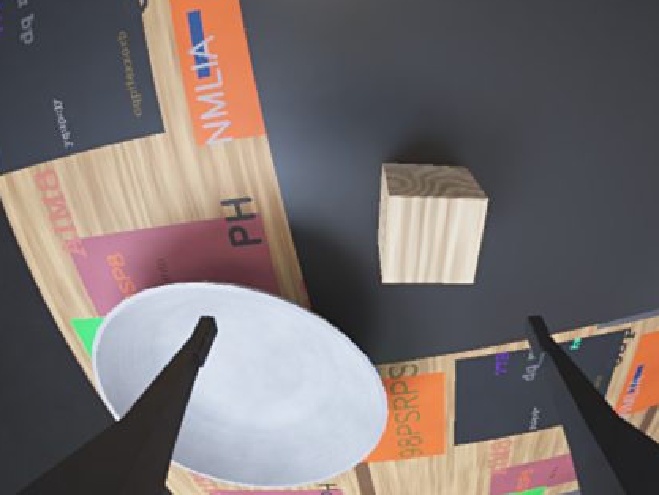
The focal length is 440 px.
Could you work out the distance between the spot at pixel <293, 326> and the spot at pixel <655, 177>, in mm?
241 mm
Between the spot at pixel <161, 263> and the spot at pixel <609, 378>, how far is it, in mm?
346 mm
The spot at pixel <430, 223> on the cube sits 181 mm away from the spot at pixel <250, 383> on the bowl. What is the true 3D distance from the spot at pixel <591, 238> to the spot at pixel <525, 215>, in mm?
50 mm
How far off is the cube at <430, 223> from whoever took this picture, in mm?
185 mm
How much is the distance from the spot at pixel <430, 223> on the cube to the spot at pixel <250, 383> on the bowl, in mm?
181 mm
